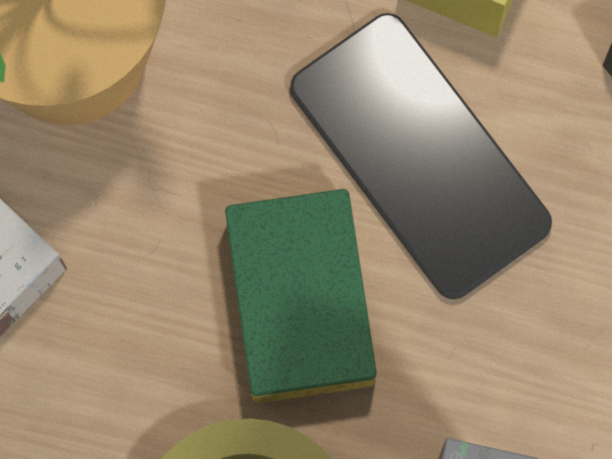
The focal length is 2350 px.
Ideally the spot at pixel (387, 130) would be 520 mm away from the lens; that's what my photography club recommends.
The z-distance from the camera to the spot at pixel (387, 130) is 1223 mm.
